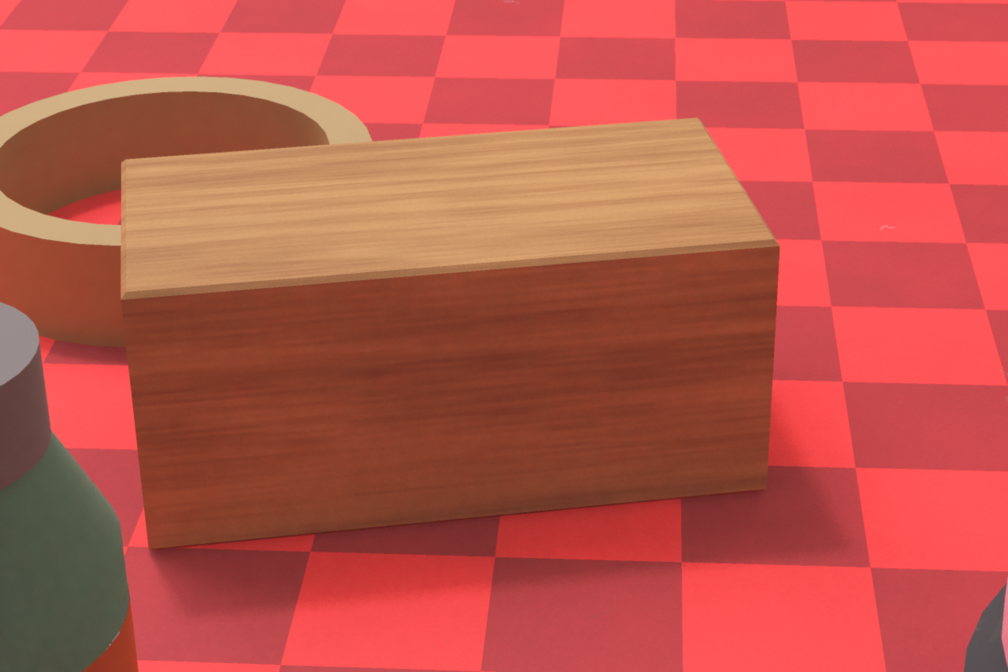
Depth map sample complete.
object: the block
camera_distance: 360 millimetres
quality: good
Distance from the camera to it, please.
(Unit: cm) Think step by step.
Depth ≈ 36.0 cm (your figure)
No estimate is needed, so the answer is 36.0 cm.
